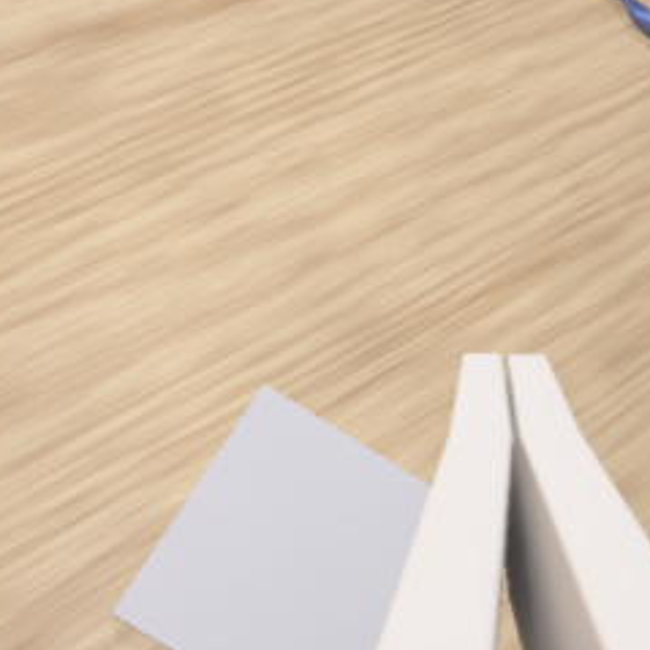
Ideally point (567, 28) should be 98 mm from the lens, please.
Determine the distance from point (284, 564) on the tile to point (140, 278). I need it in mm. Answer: ~78 mm
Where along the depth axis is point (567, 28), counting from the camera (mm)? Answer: ~309 mm
